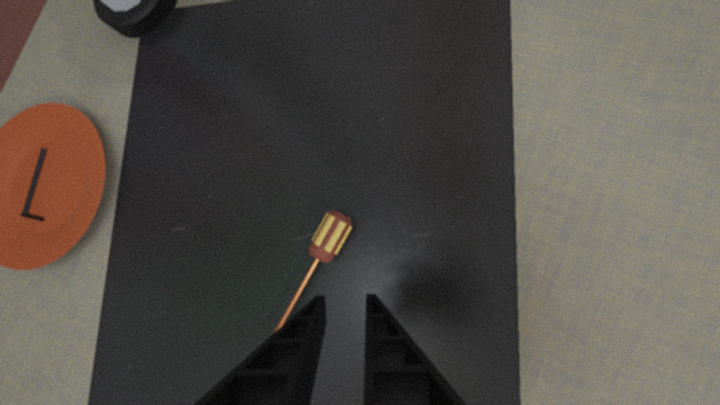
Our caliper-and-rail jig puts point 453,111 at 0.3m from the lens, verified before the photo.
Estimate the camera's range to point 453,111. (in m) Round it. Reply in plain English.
The range from the camera to point 453,111 is 0.3m.
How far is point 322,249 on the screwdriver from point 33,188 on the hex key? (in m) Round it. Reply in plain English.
From point 322,249 on the screwdriver to point 33,188 on the hex key it is 0.34m.
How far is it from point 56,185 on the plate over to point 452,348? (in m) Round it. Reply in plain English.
The 3D distance between point 56,185 on the plate and point 452,348 comes to 0.43m.
